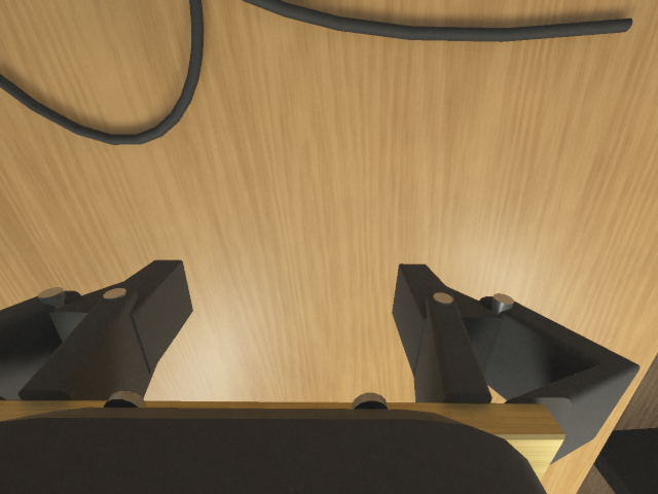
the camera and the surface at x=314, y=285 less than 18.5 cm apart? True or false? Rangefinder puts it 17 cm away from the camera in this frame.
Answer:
True
